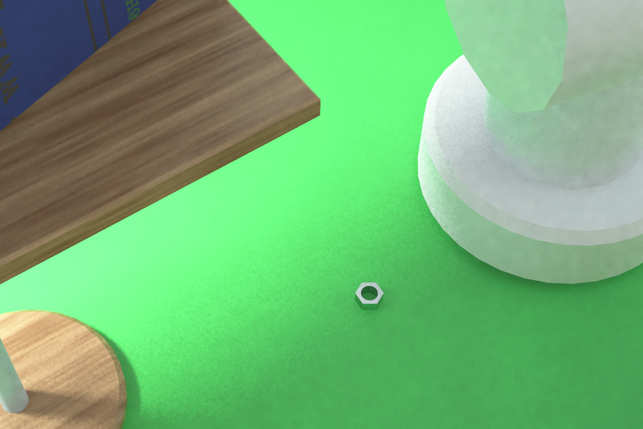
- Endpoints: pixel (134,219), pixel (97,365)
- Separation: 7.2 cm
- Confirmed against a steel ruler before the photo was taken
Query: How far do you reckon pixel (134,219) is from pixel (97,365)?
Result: 7.2 cm
